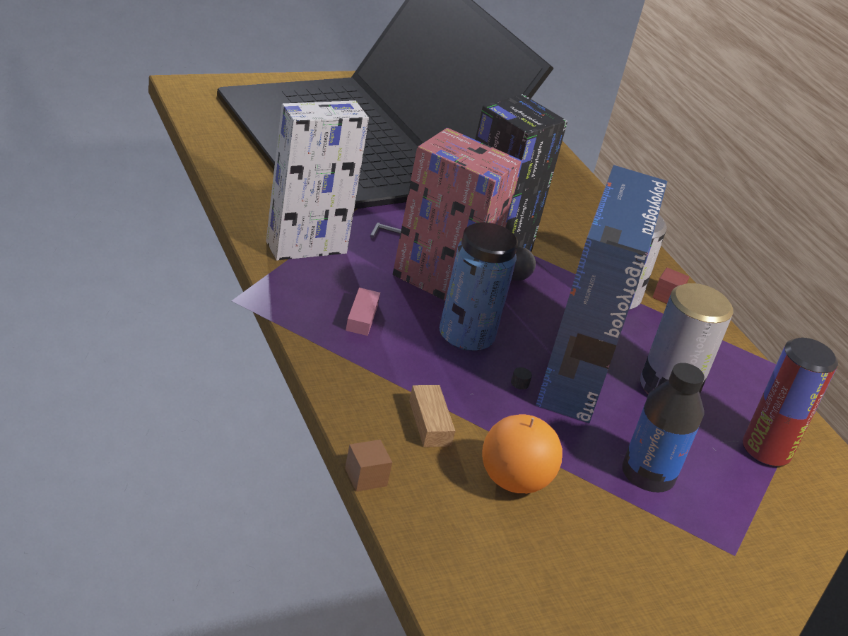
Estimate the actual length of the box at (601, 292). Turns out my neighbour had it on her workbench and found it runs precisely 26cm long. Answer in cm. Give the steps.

True size ≈ 26.0 cm (from the question)
So the length is 26.0 cm.
